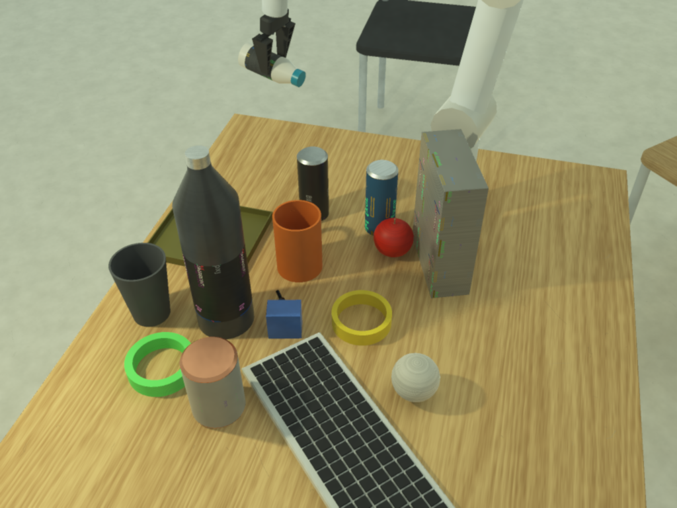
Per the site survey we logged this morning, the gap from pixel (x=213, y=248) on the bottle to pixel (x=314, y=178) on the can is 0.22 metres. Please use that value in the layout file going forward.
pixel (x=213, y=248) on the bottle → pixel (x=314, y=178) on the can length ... 0.22 metres
